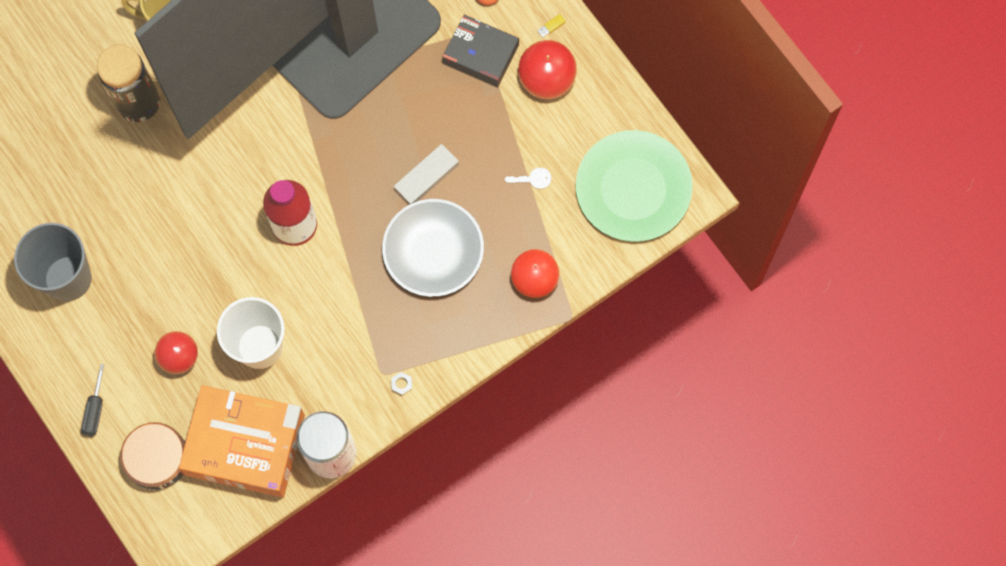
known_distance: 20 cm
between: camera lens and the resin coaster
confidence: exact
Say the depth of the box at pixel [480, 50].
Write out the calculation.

Physical size: about 8.8 cm
Opposite edges: (451, 38), (509, 63)
Apparent size = sqrt((509 - 451)^2 + (63 - 38)^2) = 63 px
Focal length: about 1930 px
Depth = focal length * physical size / apparent size = 1930 * 8.8 / 63 = 269.6 cm
